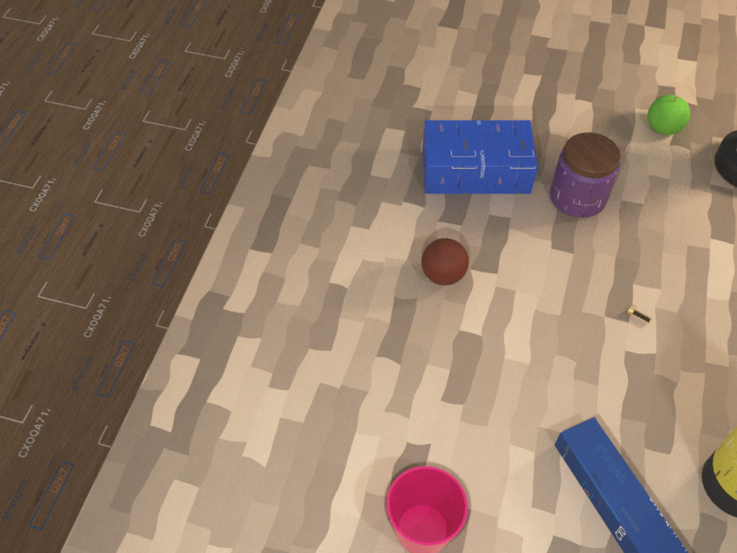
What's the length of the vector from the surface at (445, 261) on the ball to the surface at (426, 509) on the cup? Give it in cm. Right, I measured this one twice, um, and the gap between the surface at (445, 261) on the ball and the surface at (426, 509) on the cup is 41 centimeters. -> 41 centimeters.
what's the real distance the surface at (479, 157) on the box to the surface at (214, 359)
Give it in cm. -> 60.4 centimeters.
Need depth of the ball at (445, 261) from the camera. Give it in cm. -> 140.3 centimeters.
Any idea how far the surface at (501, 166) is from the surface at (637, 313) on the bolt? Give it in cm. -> 35.5 centimeters.
